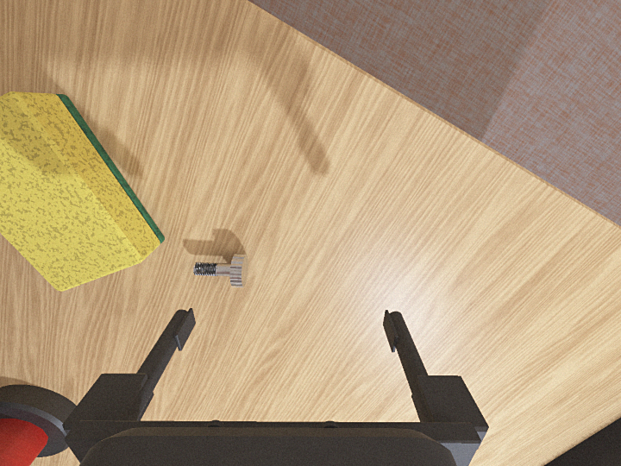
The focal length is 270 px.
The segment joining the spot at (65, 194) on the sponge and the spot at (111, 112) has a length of 2.1 inches.
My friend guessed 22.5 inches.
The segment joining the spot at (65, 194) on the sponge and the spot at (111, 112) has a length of 2.1 inches.
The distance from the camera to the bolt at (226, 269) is 7.4 inches.
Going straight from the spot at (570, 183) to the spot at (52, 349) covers 48.4 inches.
